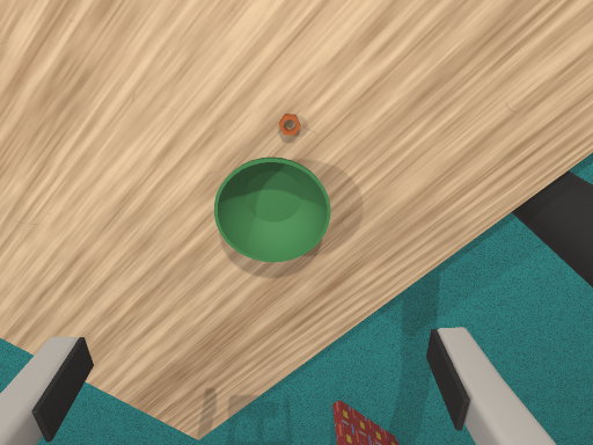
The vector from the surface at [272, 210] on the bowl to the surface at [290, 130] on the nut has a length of 7.9 cm.
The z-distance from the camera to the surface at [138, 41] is 31.1 cm.
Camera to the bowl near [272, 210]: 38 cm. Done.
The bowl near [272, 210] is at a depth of 38 cm.
